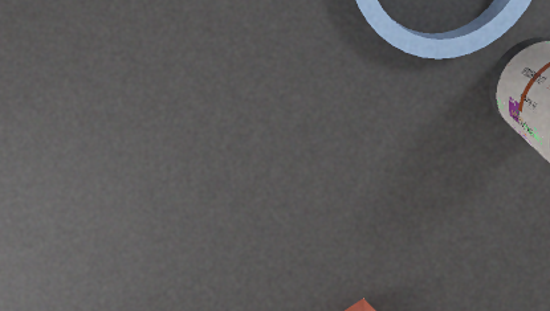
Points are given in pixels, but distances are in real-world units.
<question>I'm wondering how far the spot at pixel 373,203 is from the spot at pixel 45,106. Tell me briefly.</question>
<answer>Roughly 8 inches in a straight line.</answer>
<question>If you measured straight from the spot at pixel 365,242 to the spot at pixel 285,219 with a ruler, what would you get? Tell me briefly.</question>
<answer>It's about 2.2 inches.</answer>
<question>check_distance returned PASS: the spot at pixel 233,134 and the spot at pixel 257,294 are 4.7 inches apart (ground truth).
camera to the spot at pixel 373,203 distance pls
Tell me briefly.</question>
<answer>11.9 inches.</answer>
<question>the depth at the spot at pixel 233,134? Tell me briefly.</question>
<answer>That's 11.7 inches.</answer>
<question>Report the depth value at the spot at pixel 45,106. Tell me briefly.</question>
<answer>The camera is 12.1 inches from the spot at pixel 45,106.</answer>
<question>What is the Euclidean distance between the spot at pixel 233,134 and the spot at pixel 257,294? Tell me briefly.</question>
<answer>I get 4.7 inches.</answer>
